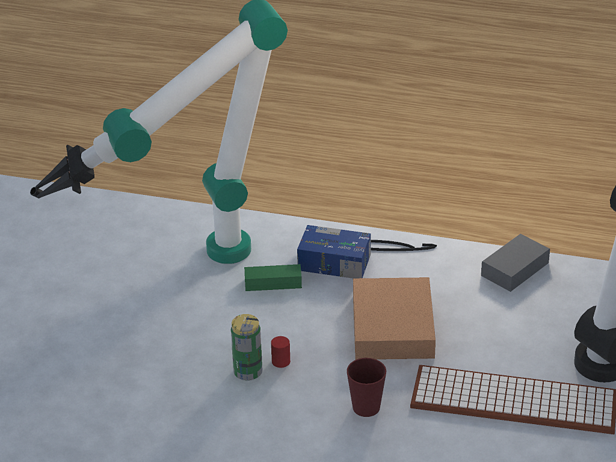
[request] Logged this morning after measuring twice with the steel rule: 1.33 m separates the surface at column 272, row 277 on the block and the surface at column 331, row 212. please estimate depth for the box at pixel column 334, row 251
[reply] It's 3.62 m away.
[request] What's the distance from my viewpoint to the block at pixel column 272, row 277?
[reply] It's 3.59 m away.
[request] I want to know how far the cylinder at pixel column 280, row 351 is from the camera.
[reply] Depth: 3.37 m.
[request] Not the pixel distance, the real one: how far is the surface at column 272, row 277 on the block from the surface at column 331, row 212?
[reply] I get 1.33 m.
